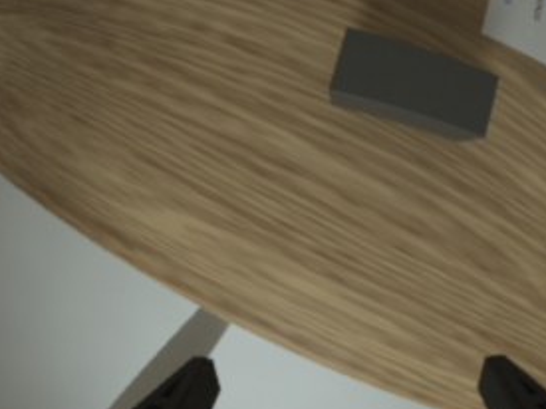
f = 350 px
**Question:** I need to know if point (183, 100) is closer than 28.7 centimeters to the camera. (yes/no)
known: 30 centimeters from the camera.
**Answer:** no

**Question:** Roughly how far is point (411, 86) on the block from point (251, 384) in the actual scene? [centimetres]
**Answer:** 135.6 centimeters

